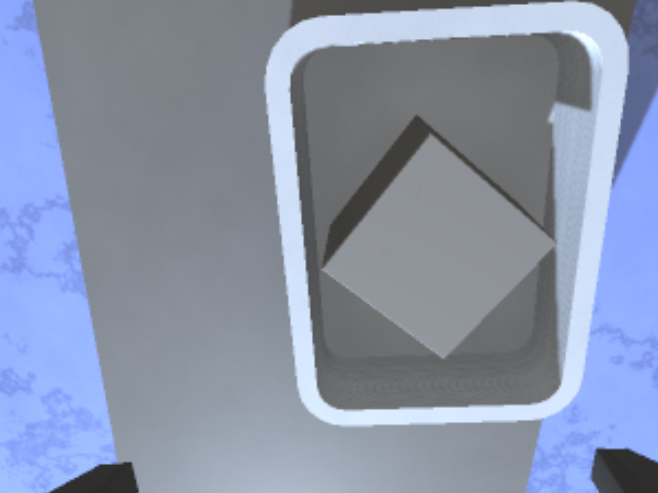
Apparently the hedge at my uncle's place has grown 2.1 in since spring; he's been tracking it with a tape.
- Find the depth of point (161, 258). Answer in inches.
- Around 9.7 in.
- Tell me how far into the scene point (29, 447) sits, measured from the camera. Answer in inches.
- Around 11.1 in.
